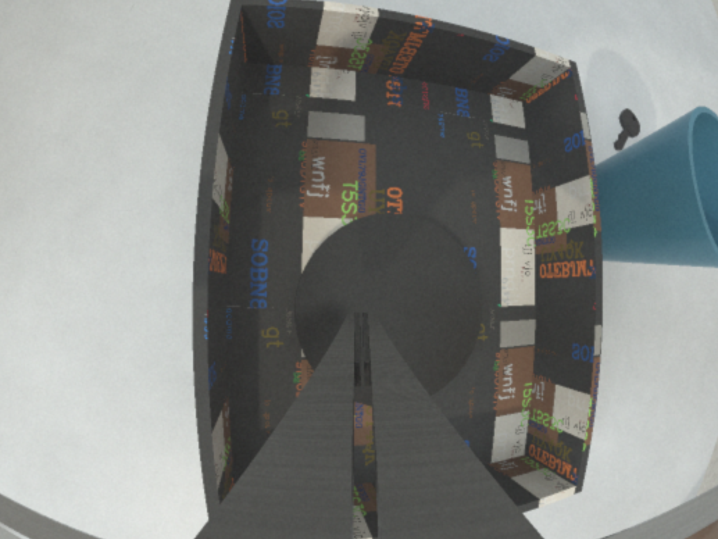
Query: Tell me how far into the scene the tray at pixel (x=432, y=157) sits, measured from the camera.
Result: Maybe 18.1 cm.
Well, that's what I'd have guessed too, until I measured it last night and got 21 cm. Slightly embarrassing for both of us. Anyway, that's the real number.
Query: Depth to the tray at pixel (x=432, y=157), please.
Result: It's 21 cm away.
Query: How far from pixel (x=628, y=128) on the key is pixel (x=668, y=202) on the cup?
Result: Straight line: 17.3 cm.
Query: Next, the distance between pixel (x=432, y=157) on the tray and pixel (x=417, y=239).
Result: 5 cm
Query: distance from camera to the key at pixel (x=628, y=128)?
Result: Depth: 25 cm.
